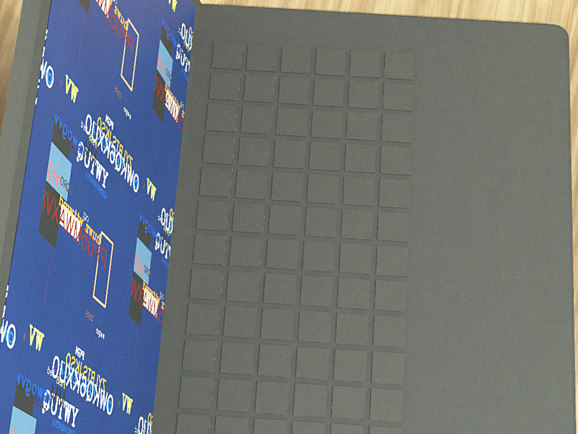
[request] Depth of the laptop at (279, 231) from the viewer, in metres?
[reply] About 0.659 m from the camera.
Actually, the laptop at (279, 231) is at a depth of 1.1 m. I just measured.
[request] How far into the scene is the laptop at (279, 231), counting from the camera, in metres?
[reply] No need to estimate: it's 1.1 m.
